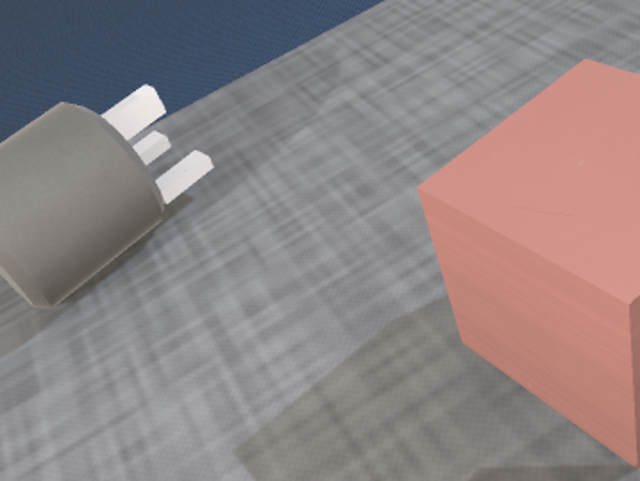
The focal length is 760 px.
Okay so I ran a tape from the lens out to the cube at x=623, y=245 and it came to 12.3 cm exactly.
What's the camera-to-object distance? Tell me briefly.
12.3 cm.

